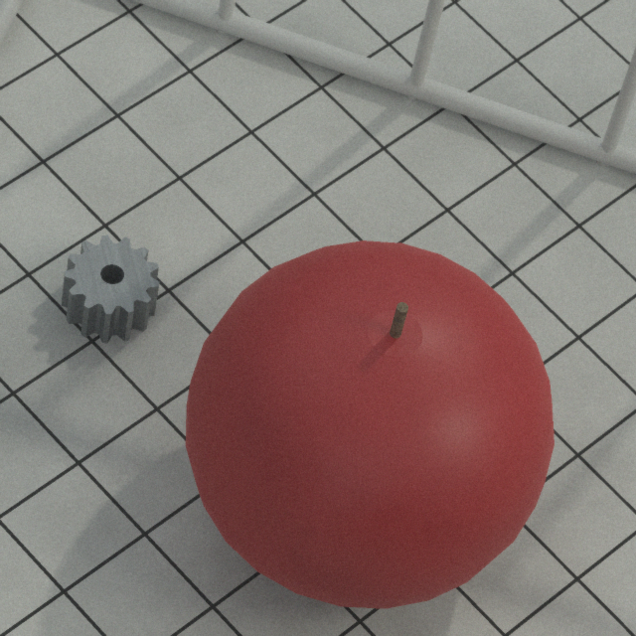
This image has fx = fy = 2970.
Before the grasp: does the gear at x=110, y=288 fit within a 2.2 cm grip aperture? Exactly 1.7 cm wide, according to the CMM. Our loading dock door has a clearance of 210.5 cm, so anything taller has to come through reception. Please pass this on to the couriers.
yep
